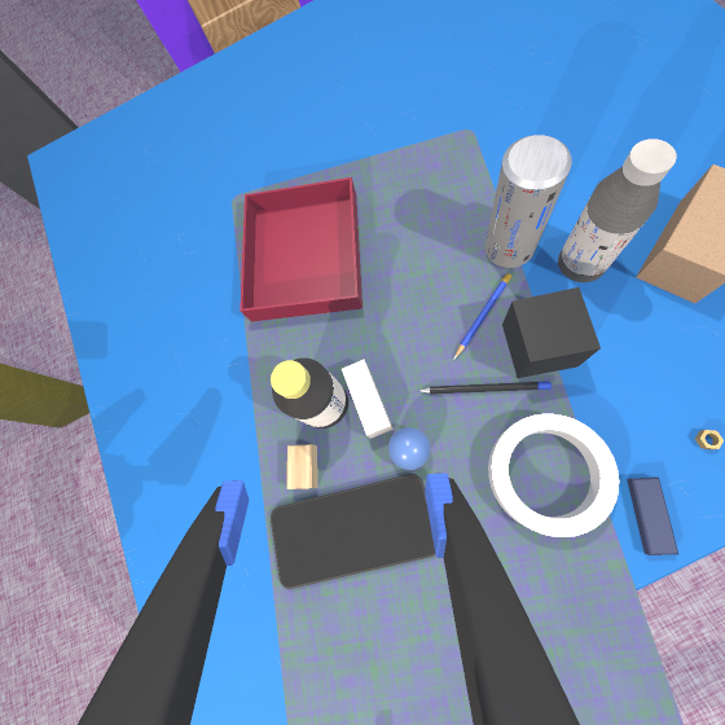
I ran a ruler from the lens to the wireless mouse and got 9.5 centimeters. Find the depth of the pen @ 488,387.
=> Approximately 40.9 centimeters.
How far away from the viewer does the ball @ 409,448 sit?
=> Approximately 37.4 centimeters.
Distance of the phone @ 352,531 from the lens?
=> Approximately 39.2 centimeters.
